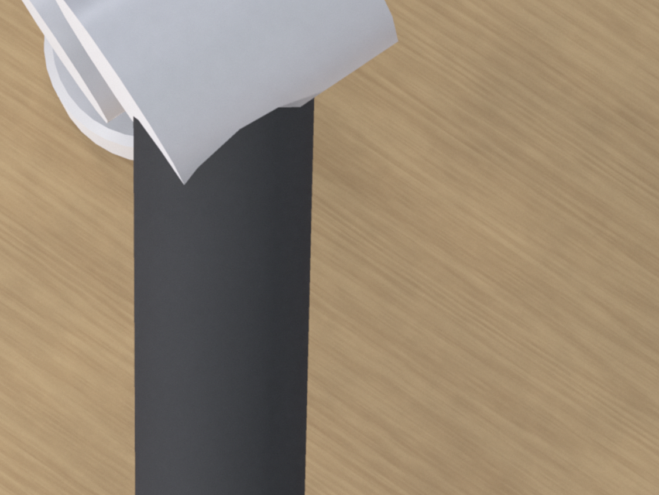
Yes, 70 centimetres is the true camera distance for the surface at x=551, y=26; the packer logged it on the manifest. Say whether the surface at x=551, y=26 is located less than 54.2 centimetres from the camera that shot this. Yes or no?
No
